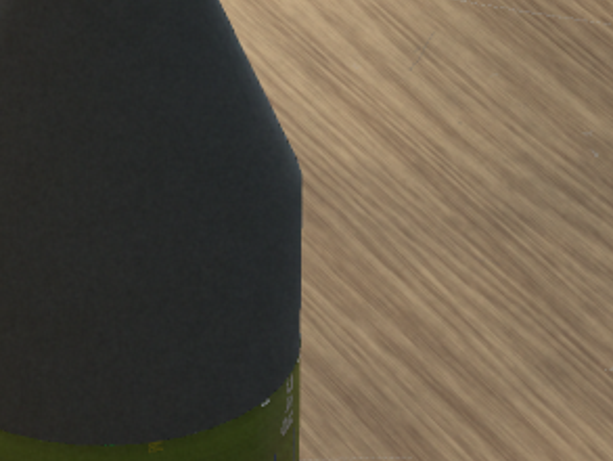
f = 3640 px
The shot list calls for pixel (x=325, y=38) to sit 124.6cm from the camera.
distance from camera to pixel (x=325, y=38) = 115.6cm
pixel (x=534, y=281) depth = 102.9cm
